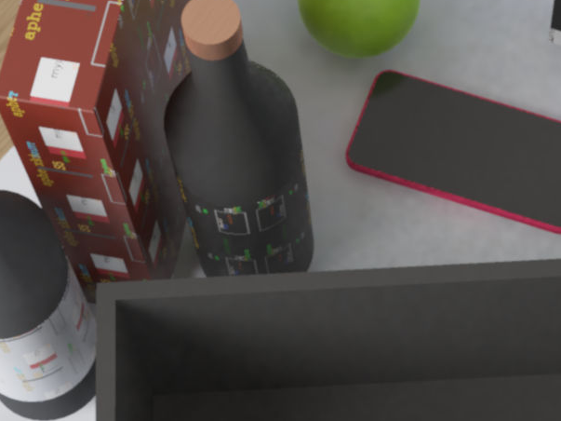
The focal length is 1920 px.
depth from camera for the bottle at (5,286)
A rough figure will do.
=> 103 cm
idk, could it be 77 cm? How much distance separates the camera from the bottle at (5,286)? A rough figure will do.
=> 103 cm
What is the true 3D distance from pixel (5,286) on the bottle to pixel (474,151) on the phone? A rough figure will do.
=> 37 cm
